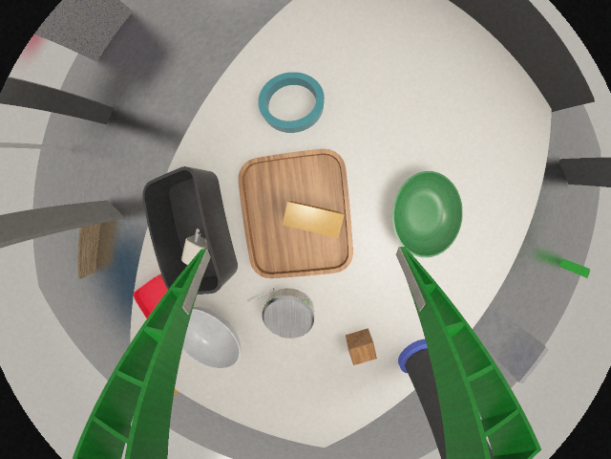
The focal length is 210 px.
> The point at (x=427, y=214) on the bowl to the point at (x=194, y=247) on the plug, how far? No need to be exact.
38 centimeters.
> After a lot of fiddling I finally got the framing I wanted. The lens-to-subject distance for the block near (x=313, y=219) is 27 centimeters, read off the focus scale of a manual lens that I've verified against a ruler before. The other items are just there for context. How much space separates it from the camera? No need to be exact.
27 centimeters.
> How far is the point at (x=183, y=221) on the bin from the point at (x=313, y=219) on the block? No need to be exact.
23 centimeters.
